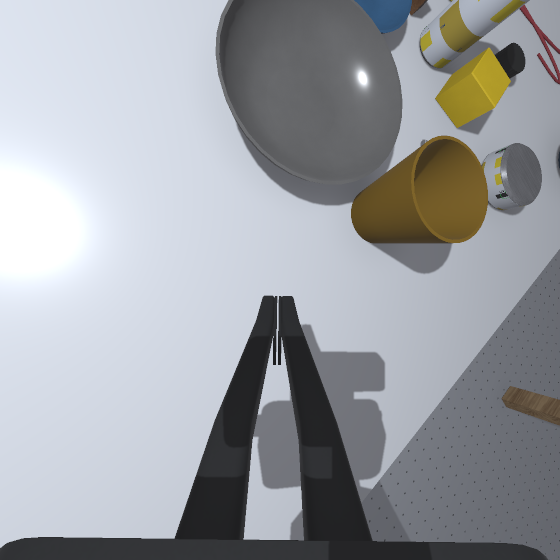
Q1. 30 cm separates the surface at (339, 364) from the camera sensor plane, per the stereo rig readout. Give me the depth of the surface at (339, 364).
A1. 30 cm.

